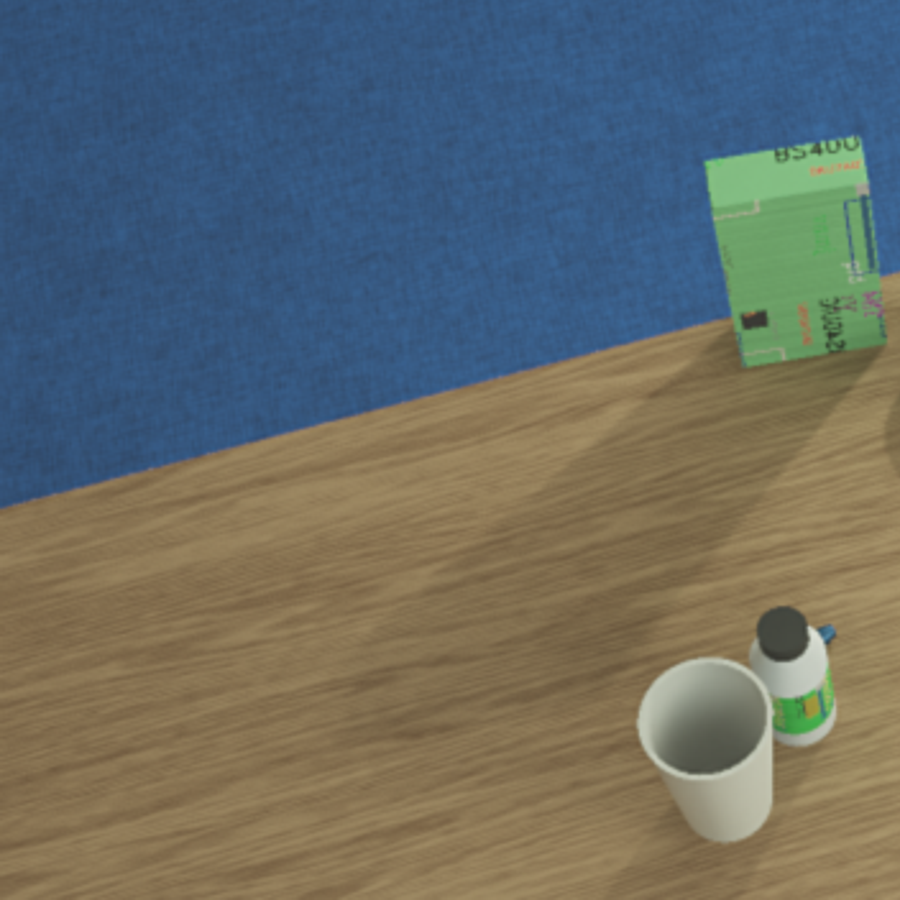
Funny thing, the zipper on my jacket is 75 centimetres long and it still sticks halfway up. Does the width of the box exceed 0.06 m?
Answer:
Yes.
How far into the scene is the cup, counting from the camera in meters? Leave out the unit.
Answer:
1.73
